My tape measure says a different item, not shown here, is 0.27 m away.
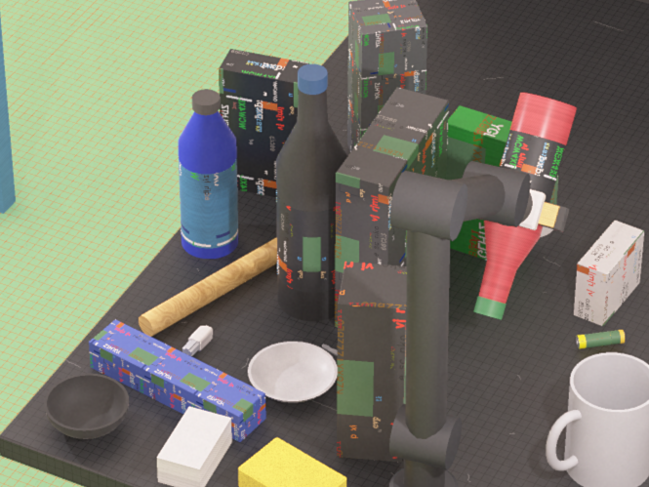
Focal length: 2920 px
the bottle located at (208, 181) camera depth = 3.14 m.
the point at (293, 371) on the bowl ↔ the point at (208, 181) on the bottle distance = 0.24 m.
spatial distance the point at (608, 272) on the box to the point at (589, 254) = 0.03 m.
